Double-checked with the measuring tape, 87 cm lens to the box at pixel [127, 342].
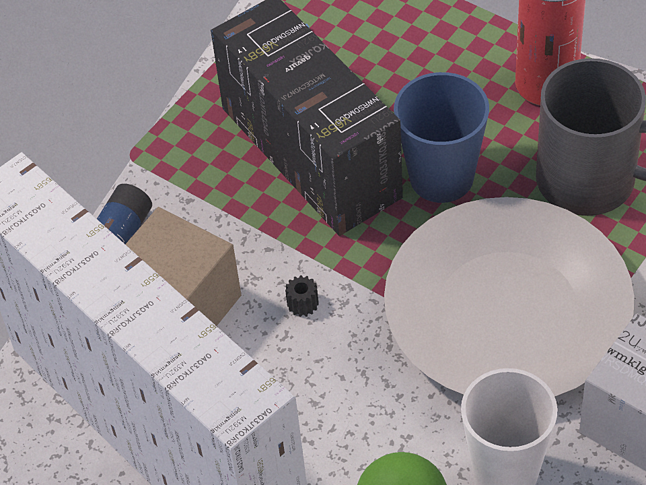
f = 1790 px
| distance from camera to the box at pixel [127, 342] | 87 cm |
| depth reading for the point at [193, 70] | 117 cm |
